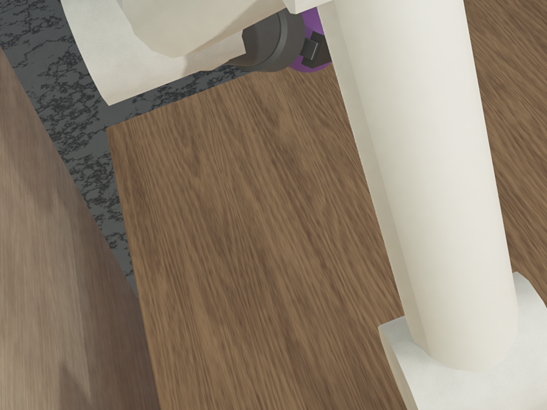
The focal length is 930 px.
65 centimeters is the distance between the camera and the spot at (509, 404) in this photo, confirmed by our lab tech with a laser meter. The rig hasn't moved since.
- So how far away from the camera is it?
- 65 centimeters
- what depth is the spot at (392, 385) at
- 91 centimeters
